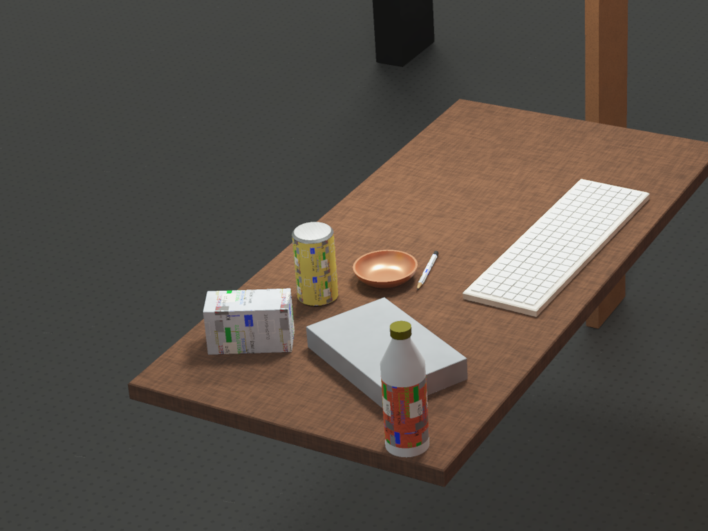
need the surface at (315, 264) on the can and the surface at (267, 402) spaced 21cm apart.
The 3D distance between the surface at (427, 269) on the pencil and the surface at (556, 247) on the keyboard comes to 21cm.
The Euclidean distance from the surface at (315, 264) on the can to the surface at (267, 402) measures 29cm.
